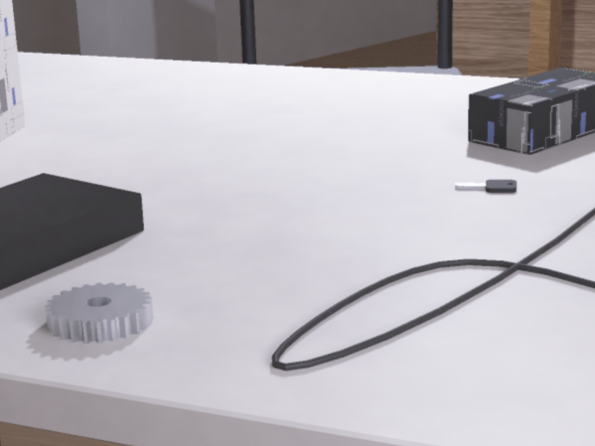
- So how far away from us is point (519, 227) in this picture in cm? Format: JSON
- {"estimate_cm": 90.8}
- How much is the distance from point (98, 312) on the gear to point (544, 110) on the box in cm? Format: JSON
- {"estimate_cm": 45.1}
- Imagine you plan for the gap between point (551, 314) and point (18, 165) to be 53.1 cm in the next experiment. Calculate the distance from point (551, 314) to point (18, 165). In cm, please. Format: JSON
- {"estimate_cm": 49.7}
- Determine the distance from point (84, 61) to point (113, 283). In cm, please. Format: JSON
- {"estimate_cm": 70.7}
